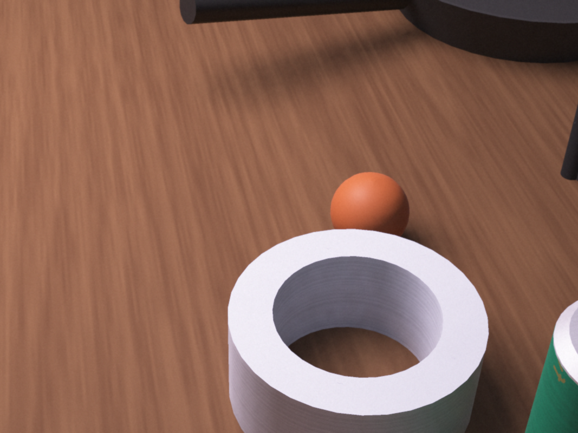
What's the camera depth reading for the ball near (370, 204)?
52.1 cm
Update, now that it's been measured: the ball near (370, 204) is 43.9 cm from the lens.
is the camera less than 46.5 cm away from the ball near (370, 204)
yes
